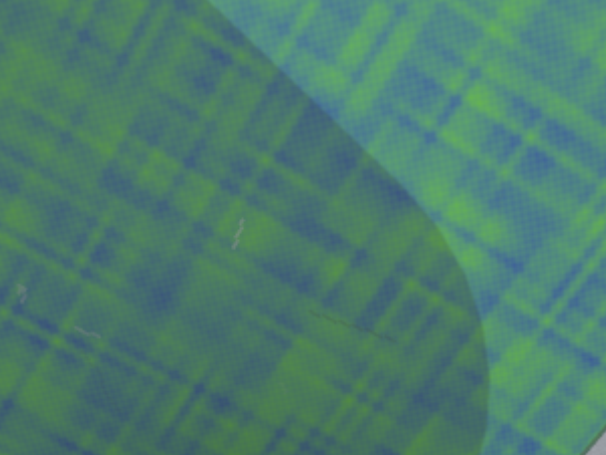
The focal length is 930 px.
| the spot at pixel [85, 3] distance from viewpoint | 9 centimeters |
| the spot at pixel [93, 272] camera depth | 10 centimeters |
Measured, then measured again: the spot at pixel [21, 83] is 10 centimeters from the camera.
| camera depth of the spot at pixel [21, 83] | 10 centimeters |
